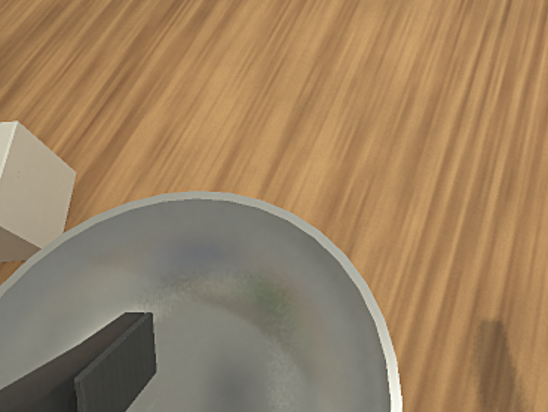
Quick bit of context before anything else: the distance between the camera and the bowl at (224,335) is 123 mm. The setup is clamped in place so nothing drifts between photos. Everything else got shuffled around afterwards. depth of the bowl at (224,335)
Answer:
123 mm
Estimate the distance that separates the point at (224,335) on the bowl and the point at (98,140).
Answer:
around 81 mm
